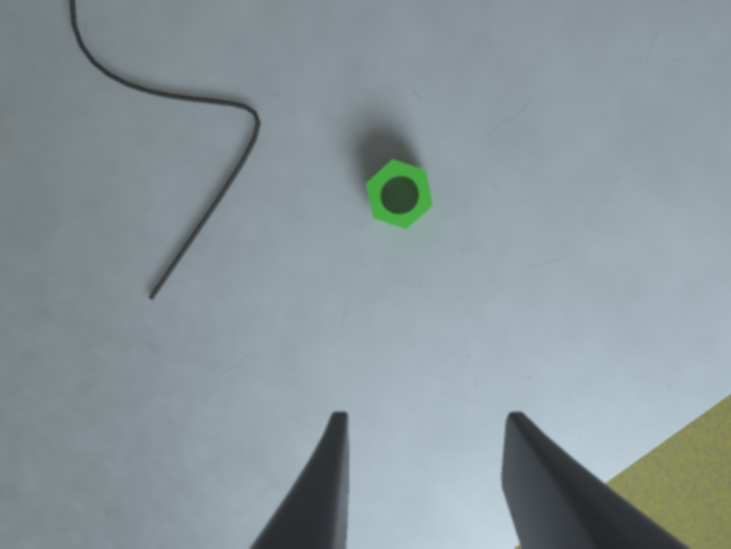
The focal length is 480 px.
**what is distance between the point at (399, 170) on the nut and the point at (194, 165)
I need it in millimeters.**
Looks like 142 mm.

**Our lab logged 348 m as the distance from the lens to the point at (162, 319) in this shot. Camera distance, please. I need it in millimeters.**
That 348 m doesn't fit this picture. I'd estimate 348 mm.

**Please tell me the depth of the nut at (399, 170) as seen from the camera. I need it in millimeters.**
298 mm or so.

